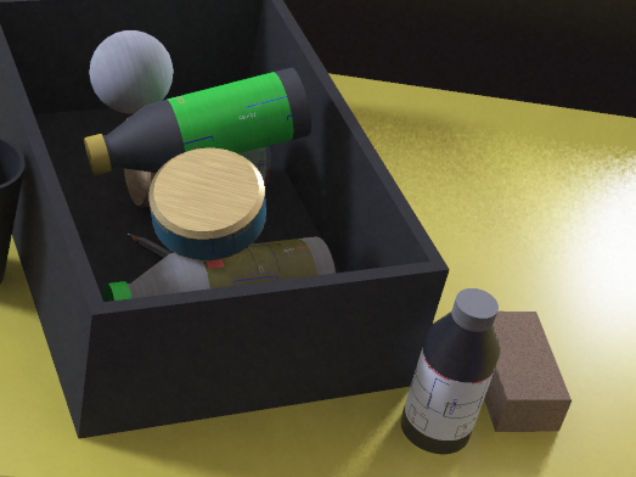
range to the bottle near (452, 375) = 1030 mm
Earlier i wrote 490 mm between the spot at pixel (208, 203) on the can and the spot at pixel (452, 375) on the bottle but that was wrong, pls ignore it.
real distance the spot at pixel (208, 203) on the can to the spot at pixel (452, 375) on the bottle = 215 mm
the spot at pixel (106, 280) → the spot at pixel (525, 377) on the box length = 330 mm
